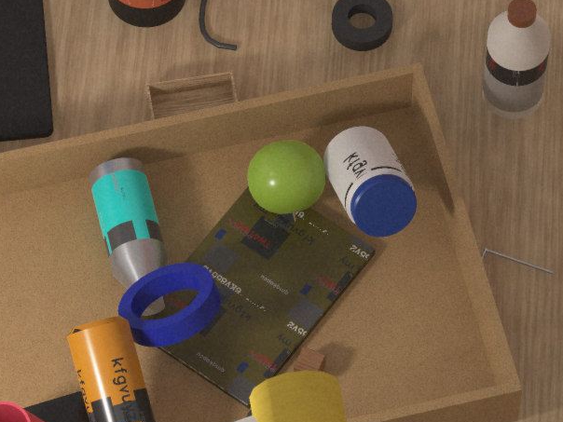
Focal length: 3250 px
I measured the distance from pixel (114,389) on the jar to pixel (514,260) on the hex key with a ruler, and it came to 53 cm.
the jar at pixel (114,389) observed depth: 363 cm
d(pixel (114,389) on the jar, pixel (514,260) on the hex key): 53 cm
